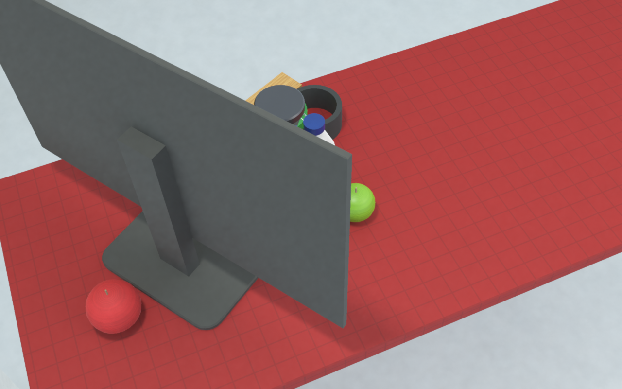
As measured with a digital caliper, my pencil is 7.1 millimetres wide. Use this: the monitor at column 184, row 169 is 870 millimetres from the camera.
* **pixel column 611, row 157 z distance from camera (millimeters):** 1181
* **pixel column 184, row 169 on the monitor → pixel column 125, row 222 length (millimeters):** 301
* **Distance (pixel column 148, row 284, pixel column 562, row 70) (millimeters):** 815
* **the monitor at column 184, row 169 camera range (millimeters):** 870
